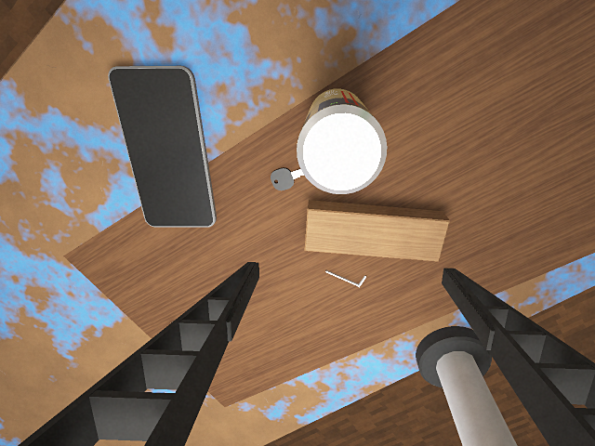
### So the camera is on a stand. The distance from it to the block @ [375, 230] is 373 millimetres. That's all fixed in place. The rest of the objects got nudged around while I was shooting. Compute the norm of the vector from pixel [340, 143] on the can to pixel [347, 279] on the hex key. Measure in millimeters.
Around 257 millimetres.

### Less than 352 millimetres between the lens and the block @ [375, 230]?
Nope.

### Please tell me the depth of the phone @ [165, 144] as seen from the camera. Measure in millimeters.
Around 372 millimetres.

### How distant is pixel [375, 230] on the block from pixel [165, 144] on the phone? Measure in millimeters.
Around 246 millimetres.

